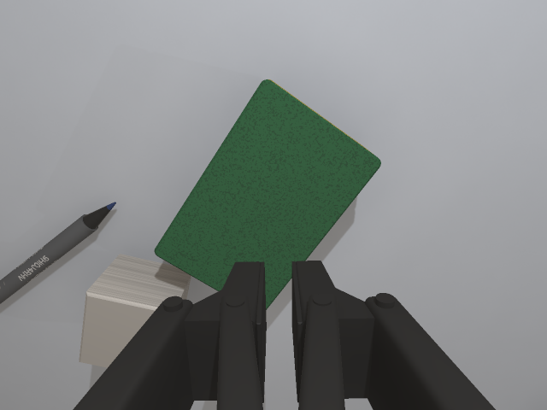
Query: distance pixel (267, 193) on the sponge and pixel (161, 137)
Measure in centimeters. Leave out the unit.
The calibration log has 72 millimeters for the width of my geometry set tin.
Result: 7
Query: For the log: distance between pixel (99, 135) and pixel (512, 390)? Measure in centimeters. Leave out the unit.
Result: 30.5
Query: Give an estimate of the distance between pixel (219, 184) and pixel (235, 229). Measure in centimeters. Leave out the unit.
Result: 2.3
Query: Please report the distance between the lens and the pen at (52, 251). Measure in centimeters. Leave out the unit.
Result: 20.5
